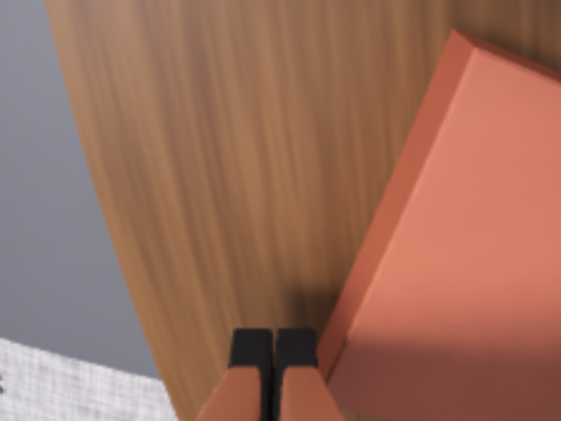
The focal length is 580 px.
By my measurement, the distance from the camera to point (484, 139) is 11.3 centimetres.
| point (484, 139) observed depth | 11.3 centimetres |
